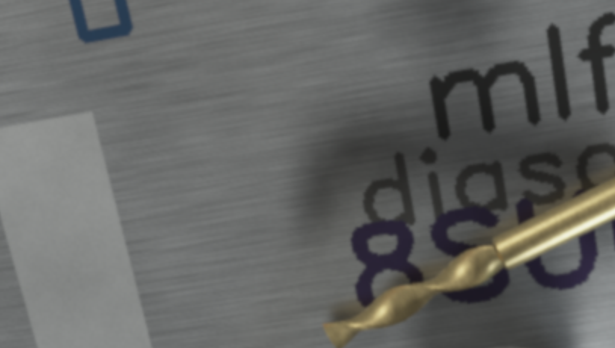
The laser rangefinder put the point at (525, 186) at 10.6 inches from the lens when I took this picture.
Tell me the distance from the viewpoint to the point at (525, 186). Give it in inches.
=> 10.6 inches
